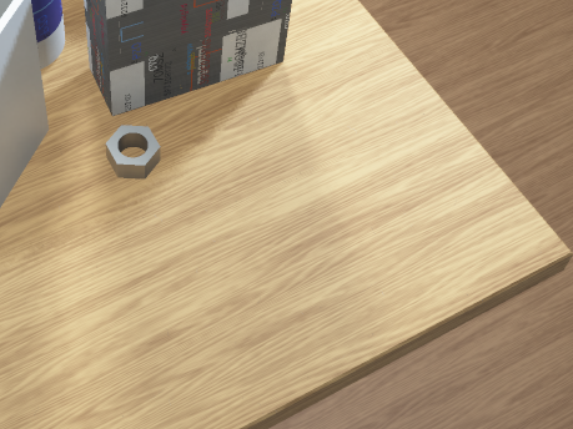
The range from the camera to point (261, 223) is 89.2 cm.
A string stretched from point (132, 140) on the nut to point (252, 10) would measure 14.4 cm.
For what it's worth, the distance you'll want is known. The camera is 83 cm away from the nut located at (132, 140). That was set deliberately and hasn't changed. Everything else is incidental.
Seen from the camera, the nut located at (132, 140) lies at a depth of 83 cm.
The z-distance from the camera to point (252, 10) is 82 cm.
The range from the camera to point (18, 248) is 78.3 cm.
